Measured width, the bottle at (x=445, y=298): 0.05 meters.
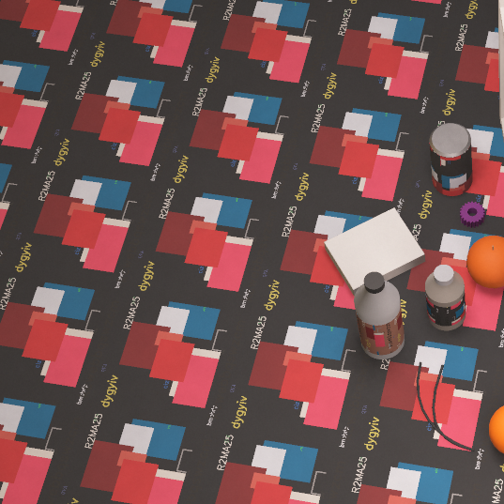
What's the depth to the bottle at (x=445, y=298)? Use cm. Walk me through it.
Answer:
Real size: about 5.0 cm (your figure)
Endpoints: (426, 297), (464, 297)
Size in pixels = 464 - 426 = 38 px
Focal length: about 1630 px
Depth = focal length * real size / size in pixels = 1630 * 5.0 / 38 = 214.5 cm
